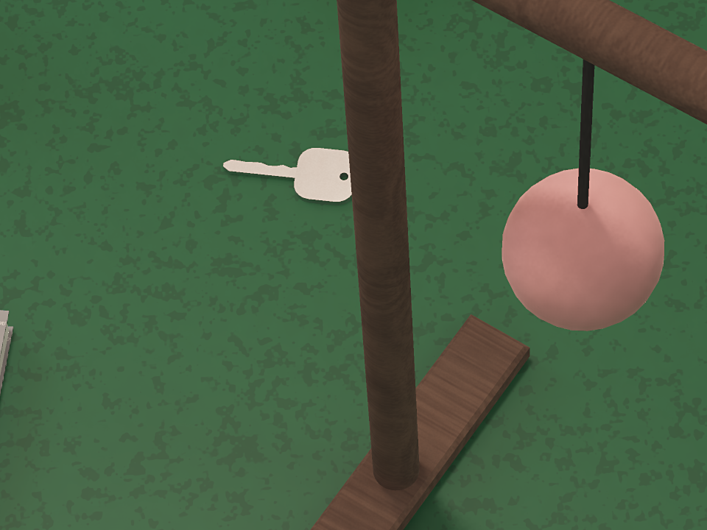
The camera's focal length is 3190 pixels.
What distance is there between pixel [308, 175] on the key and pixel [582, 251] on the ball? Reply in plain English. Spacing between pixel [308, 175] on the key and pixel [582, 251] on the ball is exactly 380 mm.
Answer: Straight-line distance, pixel [308, 175] on the key to pixel [582, 251] on the ball: 380 mm.
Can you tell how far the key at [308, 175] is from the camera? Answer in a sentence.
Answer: The z-distance from the camera to the key at [308, 175] is 1423 mm.
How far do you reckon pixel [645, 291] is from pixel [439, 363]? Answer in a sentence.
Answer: Pixel [645, 291] and pixel [439, 363] are 299 mm apart.
